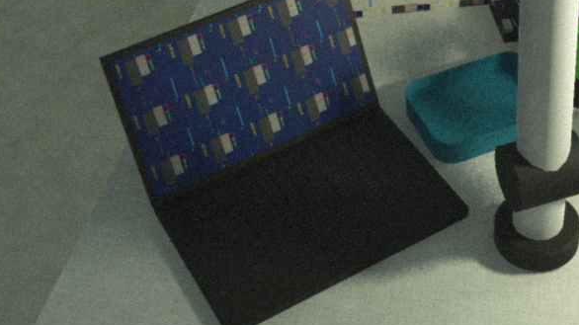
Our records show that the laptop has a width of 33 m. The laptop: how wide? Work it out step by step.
33 m can't be right, so I'll go by the picture.
Distance from the camera ≈ 148.4 cm
Edge pixels: (151, 204), (374, 90)
Apparent span = √((374 - 151)² + (204 - 90)²) = 250 px
Focal length ≈ 1140 px
True span = distance from the camera × apparent span / focal length = 148.4 × 250 / 1140 = 32.5 cm
